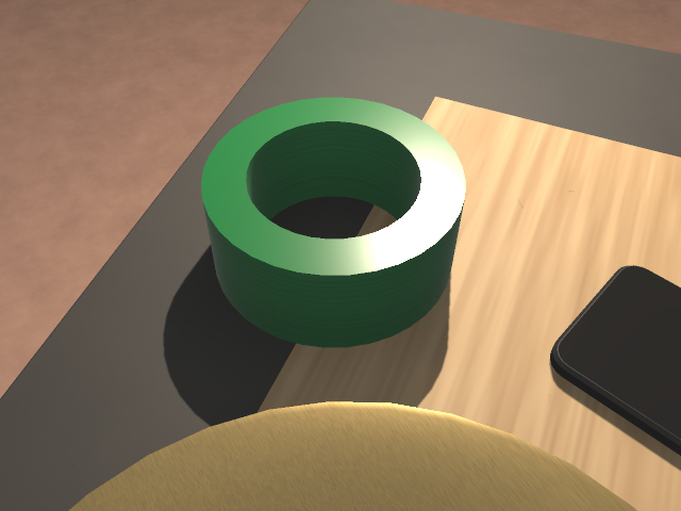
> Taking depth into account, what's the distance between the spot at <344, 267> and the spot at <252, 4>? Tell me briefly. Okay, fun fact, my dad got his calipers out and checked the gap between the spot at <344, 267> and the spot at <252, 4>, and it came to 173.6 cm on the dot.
Straight line: 173.6 cm.
